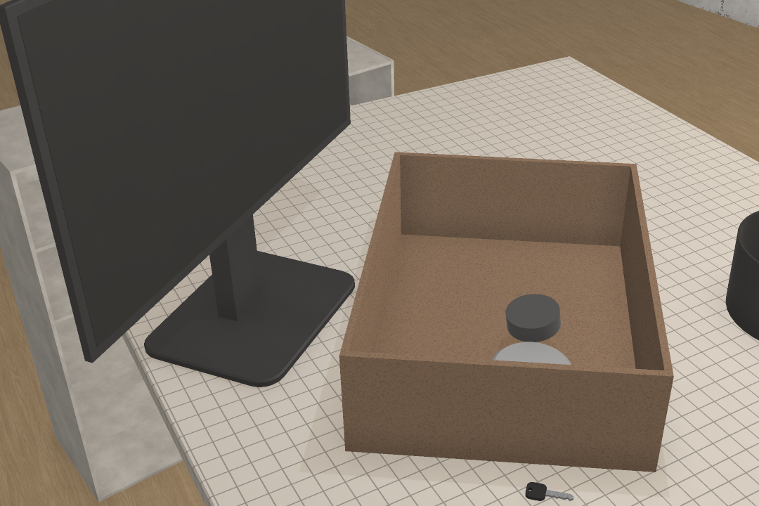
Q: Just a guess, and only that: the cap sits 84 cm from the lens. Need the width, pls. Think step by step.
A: Distance from the camera ~ 102.8 cm
Opposite edges: (506, 318), (560, 318)
Apparent size = 560 - 506 = 54 px
Focal length ~ 960 px
Real size = distance from the camera * apparent size / focal length = 102.8 * 54 / 960 = 5.8 cm
